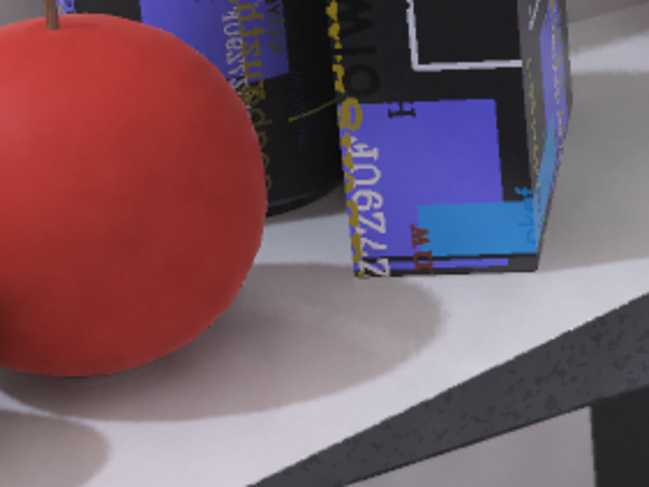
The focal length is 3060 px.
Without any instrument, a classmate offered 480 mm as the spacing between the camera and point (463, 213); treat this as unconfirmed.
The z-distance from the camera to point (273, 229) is 684 mm.
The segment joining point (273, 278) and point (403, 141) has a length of 44 mm.
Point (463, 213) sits 643 mm from the camera.
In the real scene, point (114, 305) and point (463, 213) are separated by 91 mm, point to point.
